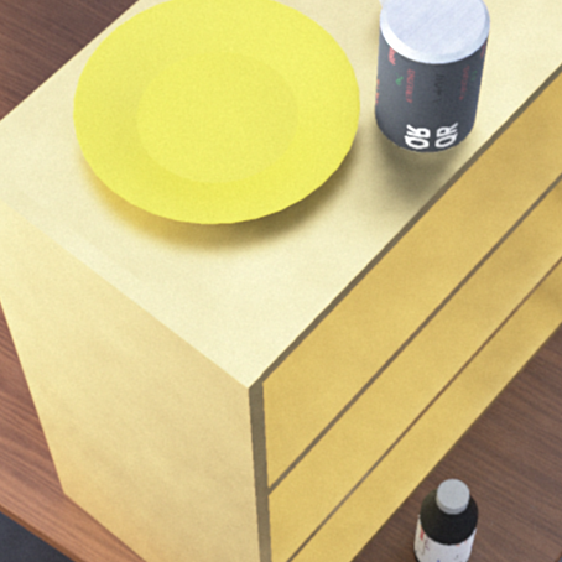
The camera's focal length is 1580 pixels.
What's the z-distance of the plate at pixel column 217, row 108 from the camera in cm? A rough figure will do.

117

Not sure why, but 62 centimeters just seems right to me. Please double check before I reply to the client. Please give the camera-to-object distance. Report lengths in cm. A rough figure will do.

117

